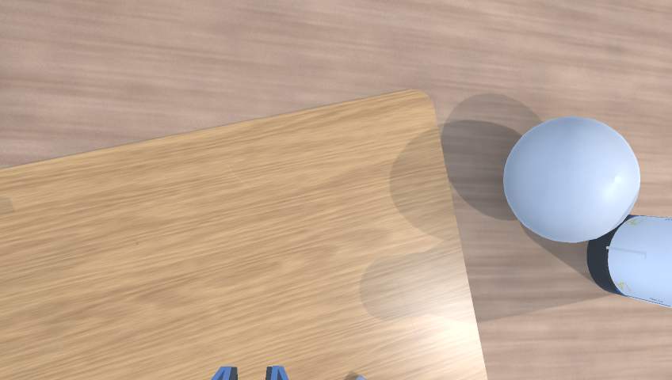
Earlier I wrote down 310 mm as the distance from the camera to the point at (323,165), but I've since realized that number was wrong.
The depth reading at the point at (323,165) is 297 mm.
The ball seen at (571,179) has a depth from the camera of 272 mm.
